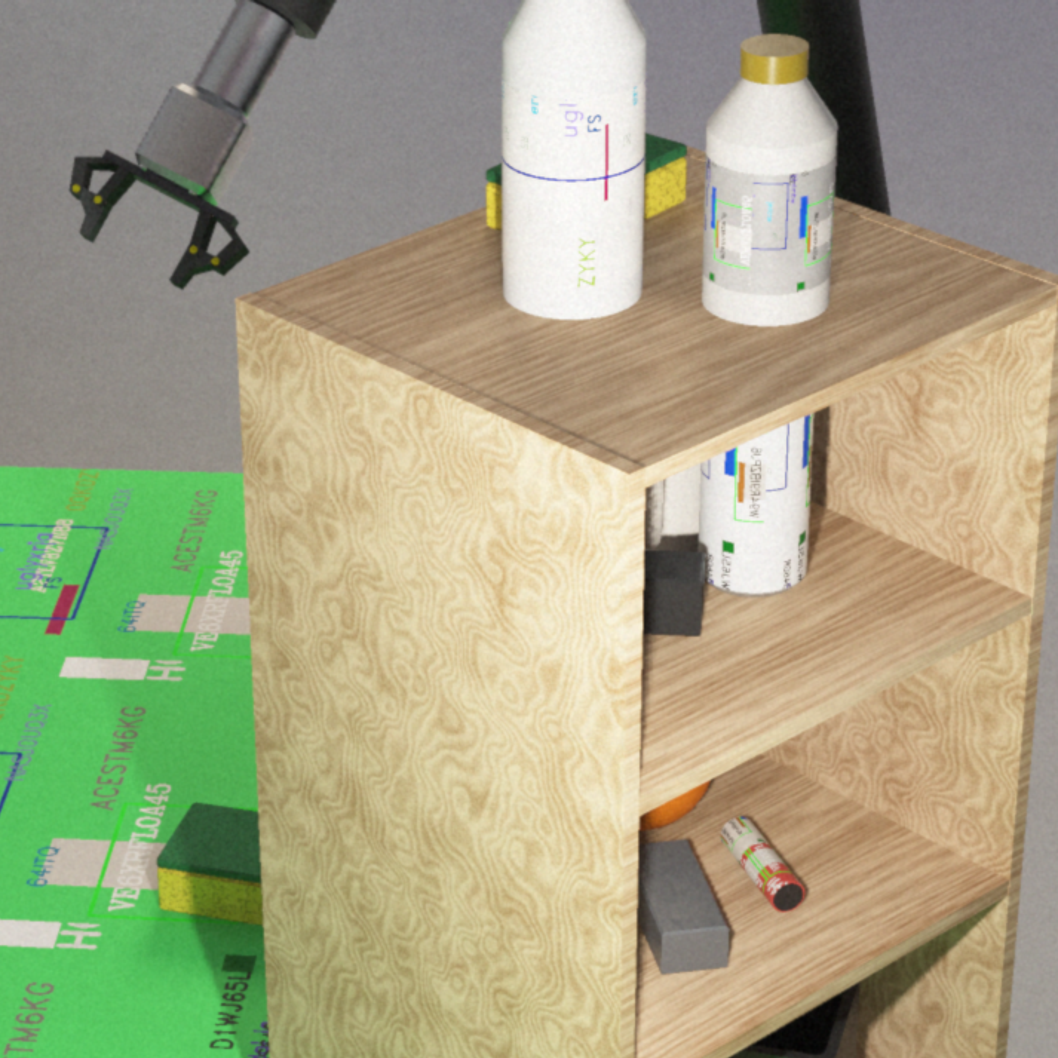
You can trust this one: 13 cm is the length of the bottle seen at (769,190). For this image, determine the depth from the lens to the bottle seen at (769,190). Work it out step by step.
Physical size = 13.0 cm (your figure)
Edges: (764, 324), (775, 34)
Size in pixels = √((775 − 764)² + (324 − 34)²) = 290 px
Focal length ≈ 3420 px
Distance = focal length × physical size ÷ size in pixels = 3420 × 13.0 ÷ 290 = 153.3 cm
